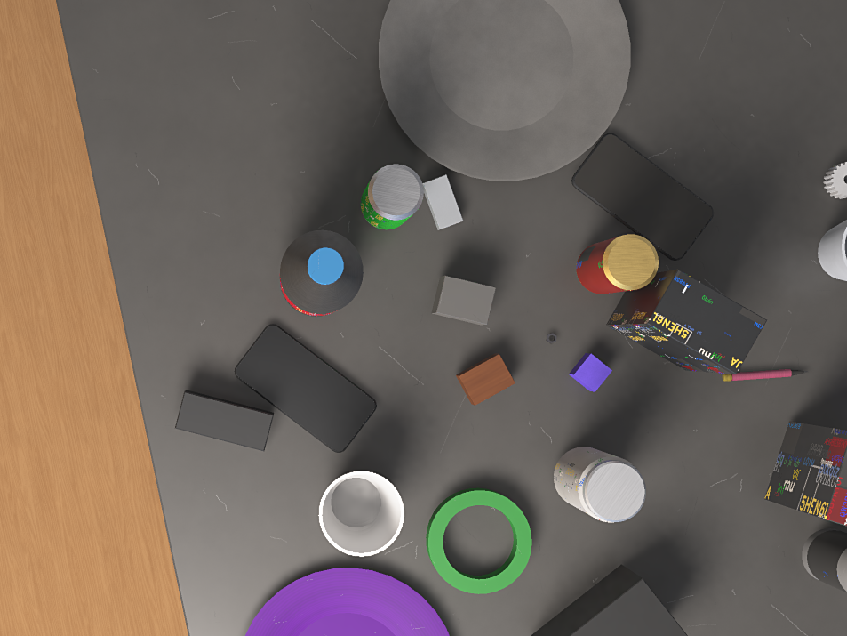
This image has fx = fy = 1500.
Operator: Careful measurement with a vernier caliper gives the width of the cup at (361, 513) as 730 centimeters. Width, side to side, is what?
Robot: About 8 centimeters, going by the photo. Is 730 centimeters a typo?
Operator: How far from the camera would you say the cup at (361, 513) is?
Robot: Depth: 155 centimeters.
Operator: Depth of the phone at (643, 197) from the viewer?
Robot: Looks like 154 centimeters.
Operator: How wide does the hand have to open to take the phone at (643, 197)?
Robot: Approximately 7 centimeters.
